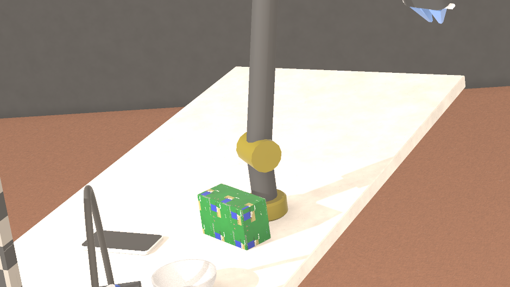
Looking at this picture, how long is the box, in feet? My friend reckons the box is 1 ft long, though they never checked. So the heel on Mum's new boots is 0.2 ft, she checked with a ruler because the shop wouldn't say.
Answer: approx. 0.5 ft
